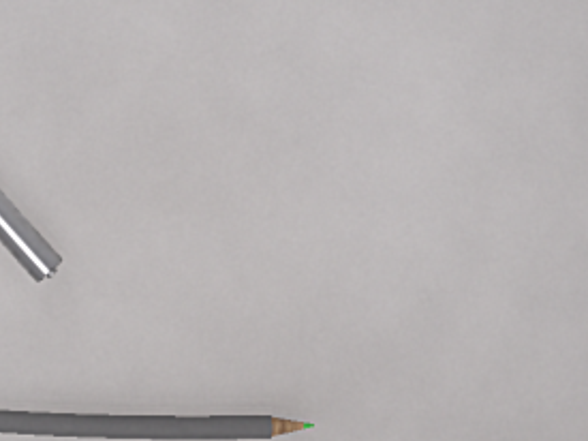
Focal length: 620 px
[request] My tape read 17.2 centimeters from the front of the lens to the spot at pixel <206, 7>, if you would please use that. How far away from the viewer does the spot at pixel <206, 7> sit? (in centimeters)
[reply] It's 17.2 centimeters away.
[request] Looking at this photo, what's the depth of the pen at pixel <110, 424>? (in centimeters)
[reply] That's 17.4 centimeters.
